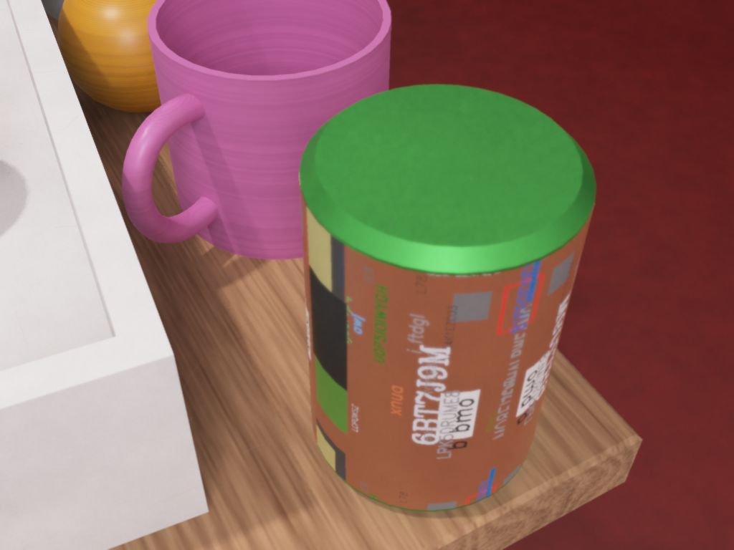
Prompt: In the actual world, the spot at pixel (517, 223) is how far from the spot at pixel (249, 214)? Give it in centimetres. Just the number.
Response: 15.6

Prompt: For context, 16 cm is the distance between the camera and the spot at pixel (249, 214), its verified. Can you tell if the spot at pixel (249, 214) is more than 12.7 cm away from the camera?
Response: yes

